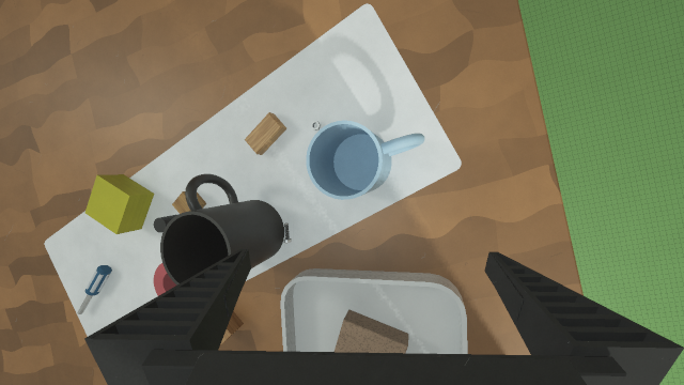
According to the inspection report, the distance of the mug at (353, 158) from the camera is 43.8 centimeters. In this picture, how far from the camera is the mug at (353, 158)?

43.8 centimeters

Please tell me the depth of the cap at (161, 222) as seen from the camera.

49.6 centimeters

